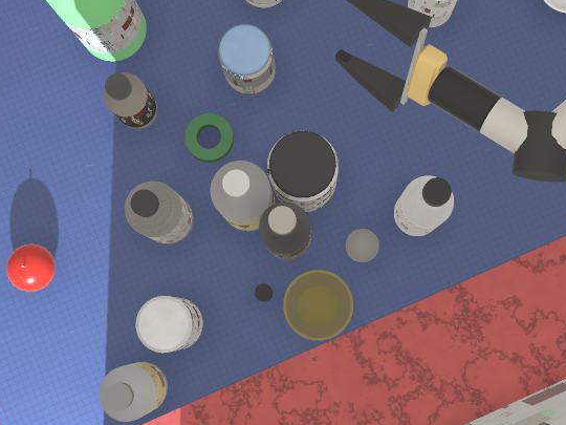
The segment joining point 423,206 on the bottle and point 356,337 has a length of 961 mm.
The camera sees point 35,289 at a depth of 1309 mm.
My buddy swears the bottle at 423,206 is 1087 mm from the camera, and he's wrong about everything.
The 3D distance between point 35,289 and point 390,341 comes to 942 mm.
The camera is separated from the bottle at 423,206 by 1151 mm.
